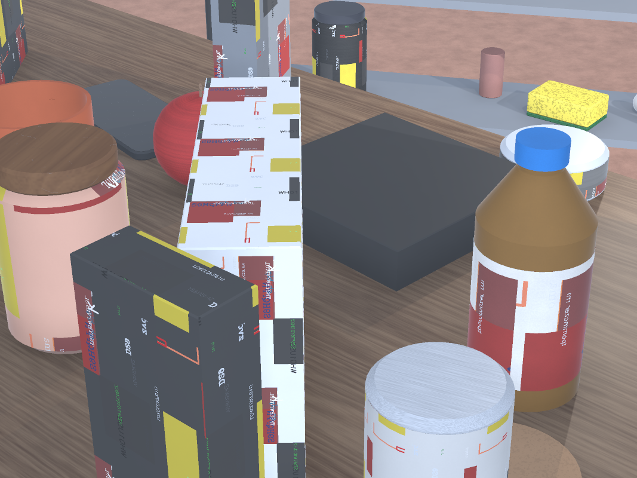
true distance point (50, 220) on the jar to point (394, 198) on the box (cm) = 27.1
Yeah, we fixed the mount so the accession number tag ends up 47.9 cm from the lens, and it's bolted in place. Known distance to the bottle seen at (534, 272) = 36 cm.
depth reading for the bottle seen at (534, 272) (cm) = 36
